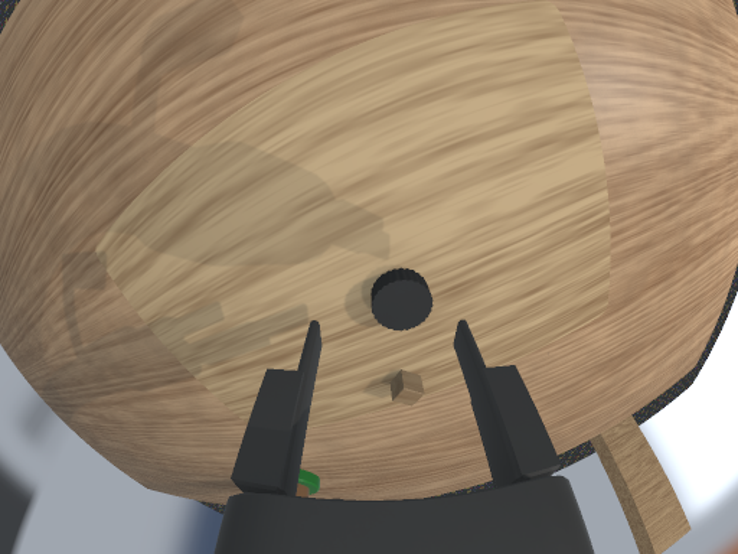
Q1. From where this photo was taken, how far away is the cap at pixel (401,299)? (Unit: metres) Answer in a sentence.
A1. Measured from the camera, the cap at pixel (401,299) is 0.201 m away.

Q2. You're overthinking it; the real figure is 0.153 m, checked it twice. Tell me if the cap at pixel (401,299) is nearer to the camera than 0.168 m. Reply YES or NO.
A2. YES.

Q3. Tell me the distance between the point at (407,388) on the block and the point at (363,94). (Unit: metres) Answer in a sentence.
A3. The vector from the point at (407,388) on the block to the point at (363,94) has a length of 0.176 m.

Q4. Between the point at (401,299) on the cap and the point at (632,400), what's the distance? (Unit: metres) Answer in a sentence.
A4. A string stretched from the point at (401,299) on the cap to the point at (632,400) would measure 0.433 m.

